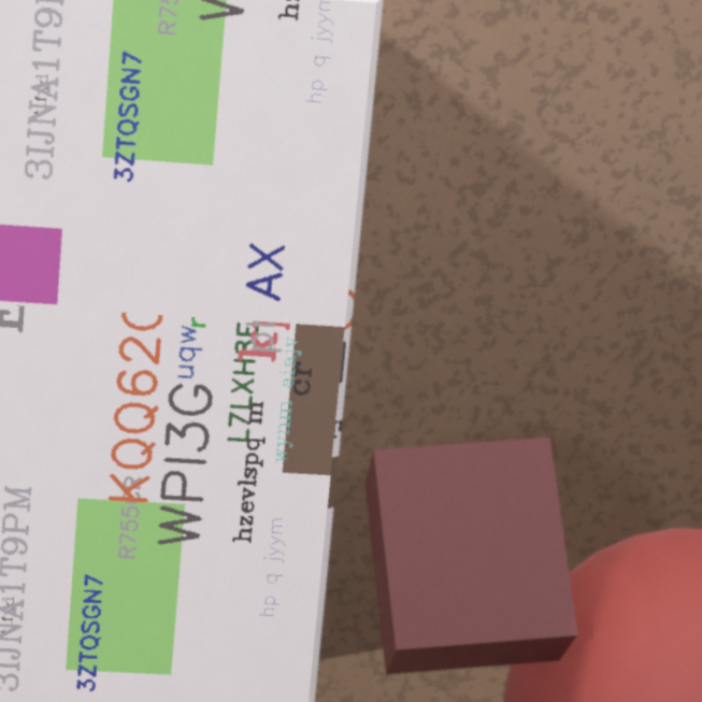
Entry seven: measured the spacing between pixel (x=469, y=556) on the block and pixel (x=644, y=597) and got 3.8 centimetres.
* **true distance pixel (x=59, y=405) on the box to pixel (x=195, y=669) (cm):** 3.8
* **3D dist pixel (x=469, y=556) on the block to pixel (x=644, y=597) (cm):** 3.8
